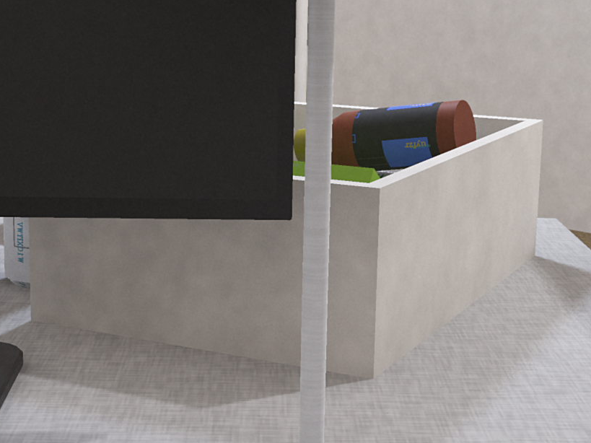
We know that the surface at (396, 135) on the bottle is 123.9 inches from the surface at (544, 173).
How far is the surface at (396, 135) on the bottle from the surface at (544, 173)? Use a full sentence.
The vector from the surface at (396, 135) on the bottle to the surface at (544, 173) has a length of 123.9 inches.
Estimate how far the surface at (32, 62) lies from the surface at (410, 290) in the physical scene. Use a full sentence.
The vector from the surface at (410, 290) to the surface at (32, 62) has a length of 10.5 inches.
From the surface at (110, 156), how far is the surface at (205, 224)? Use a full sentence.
The 3D distance between the surface at (110, 156) and the surface at (205, 224) comes to 4.7 inches.
